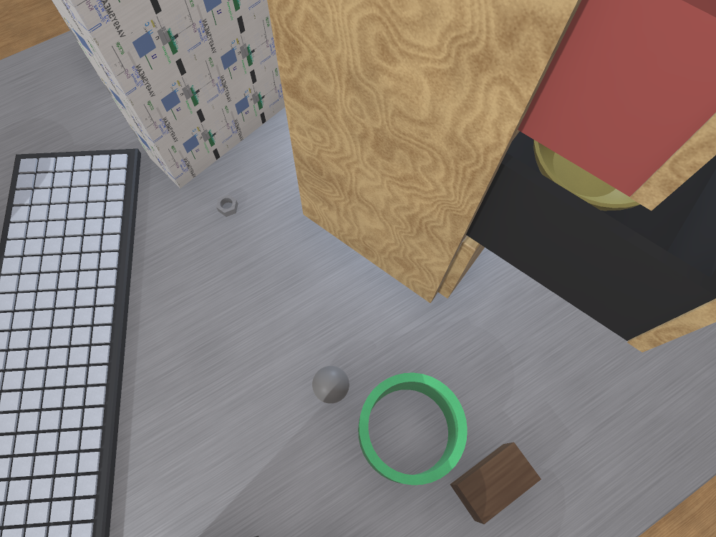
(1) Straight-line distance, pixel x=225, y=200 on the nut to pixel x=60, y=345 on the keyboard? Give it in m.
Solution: 0.211 m
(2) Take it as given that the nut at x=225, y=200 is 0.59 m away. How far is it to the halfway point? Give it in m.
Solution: 0.295 m
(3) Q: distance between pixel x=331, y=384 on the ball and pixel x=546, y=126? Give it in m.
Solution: 0.303 m
